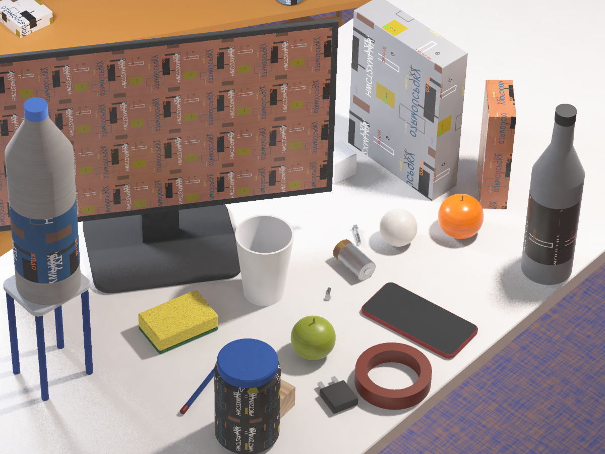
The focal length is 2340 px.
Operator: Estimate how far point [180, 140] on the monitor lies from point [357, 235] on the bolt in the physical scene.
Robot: A string stretched from point [357, 235] on the bolt to point [180, 140] on the monitor would measure 0.33 m.
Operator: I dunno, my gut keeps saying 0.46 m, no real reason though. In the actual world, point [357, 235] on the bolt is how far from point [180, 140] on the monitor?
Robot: In the real scene, point [357, 235] on the bolt and point [180, 140] on the monitor are separated by 0.33 m, point to point.
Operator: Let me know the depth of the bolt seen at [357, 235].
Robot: The bolt seen at [357, 235] sits 3.5 m from the camera.
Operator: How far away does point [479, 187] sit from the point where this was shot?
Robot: The distance between the lens and point [479, 187] is 3.57 m.
